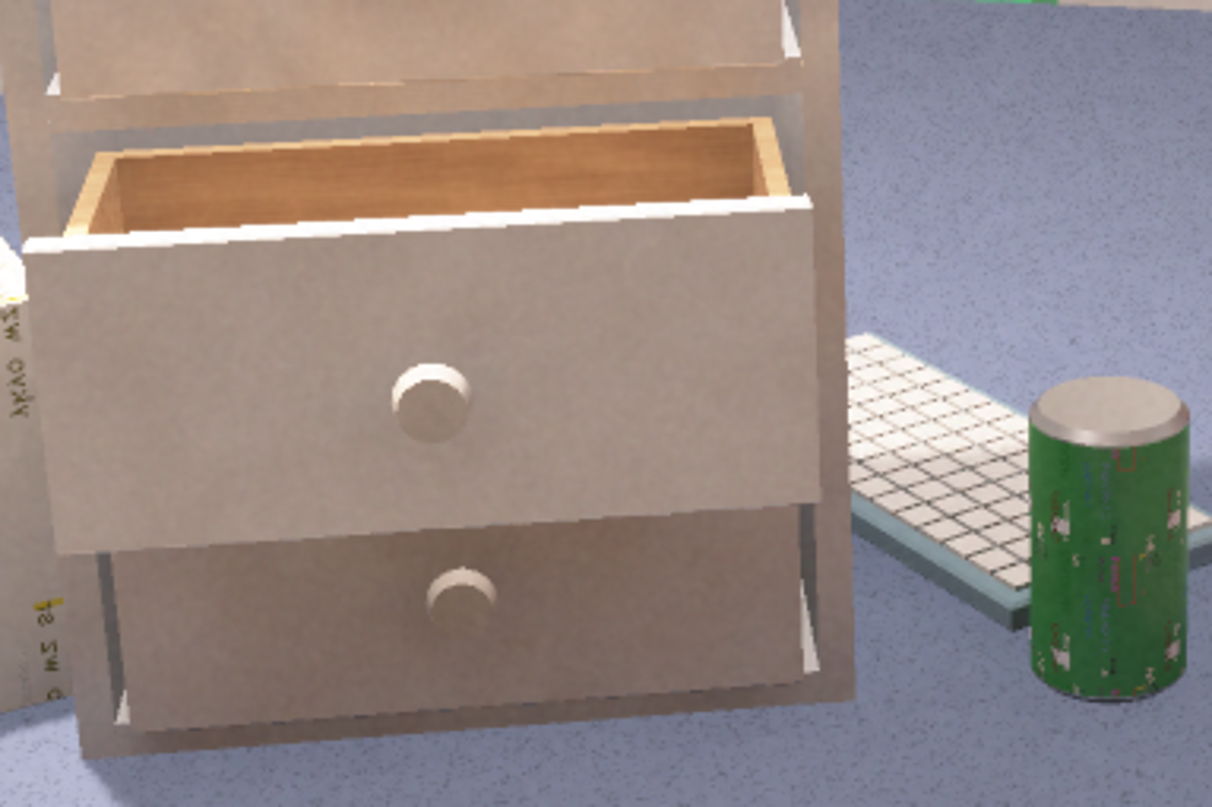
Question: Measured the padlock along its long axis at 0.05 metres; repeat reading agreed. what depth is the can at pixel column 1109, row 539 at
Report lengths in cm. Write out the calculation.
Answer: Actual size ~ 13.2 cm
Endpoints: (1109, 378), (1109, 700)
Apparent size = 700 - 378 = 322 px
Focal length ~ 3100 px
Distance from the camera = focal length * actual size / apparent size = 3100 * 13.2 / 322 = 127.1 cm
